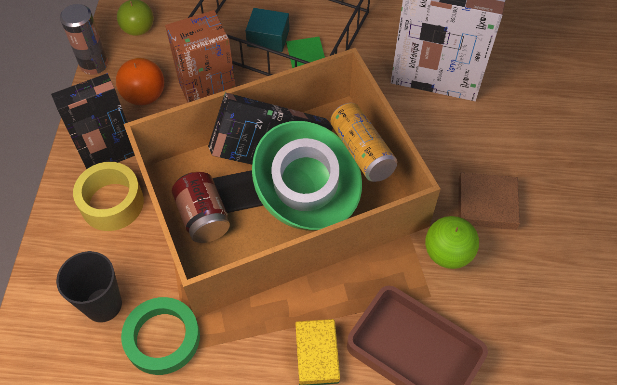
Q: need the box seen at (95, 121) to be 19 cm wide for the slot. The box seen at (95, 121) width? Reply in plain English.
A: Width-wise, the box seen at (95, 121) comes in at 8.8 cm.
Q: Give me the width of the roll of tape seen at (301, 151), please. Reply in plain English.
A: The roll of tape seen at (301, 151) has a width of 10.1 cm.
